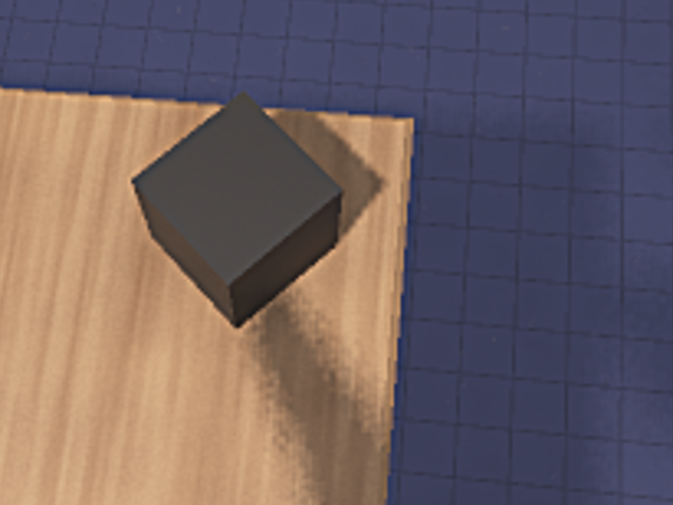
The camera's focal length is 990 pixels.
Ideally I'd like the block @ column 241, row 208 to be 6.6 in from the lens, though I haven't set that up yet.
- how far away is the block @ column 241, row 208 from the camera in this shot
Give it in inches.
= 7.8
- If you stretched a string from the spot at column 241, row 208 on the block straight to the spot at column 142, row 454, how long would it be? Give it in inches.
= 2.3
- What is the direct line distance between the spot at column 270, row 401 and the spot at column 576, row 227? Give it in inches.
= 35
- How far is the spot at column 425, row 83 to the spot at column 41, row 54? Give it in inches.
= 16.9
